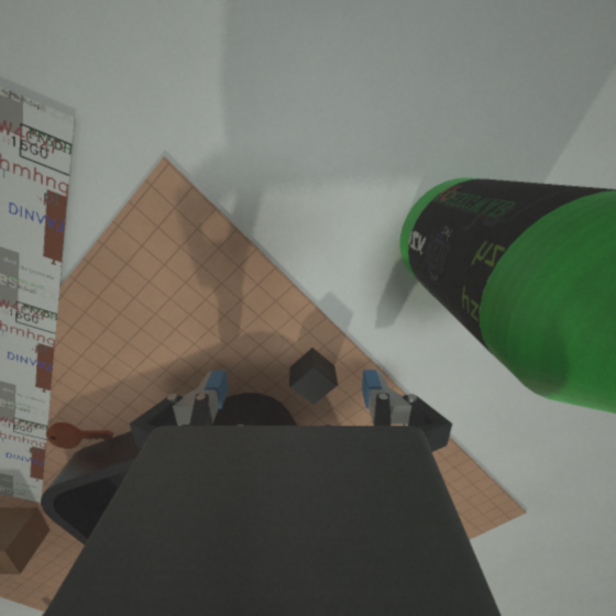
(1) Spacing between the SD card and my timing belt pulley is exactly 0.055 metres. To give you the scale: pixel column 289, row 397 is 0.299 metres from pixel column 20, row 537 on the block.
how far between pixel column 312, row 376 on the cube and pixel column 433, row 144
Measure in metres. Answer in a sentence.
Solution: From pixel column 312, row 376 on the cube to pixel column 433, row 144 it is 0.167 metres.
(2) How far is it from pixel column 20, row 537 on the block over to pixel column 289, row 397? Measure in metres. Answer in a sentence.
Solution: The distance from pixel column 20, row 537 on the block to pixel column 289, row 397 is 0.299 metres.
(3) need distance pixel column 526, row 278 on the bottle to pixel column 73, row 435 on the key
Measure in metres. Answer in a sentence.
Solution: Measured point to point, pixel column 526, row 278 on the bottle and pixel column 73, row 435 on the key are 0.342 metres apart.
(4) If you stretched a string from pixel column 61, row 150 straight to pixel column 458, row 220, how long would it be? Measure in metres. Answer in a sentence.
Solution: Between pixel column 61, row 150 and pixel column 458, row 220, the distance is 0.221 metres.
